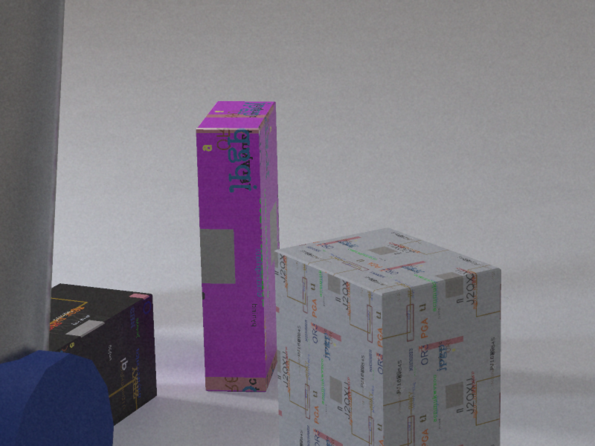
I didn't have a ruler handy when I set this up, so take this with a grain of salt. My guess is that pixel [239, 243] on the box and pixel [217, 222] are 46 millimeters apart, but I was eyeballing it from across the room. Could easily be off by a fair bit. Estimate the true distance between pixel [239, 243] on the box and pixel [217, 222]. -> roughly 18 millimeters
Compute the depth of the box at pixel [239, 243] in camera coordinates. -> roughly 1176 millimeters
